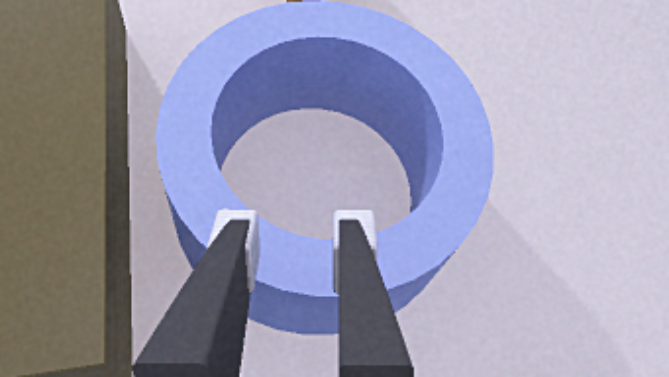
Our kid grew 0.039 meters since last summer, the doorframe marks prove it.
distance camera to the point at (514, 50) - 0.29 meters
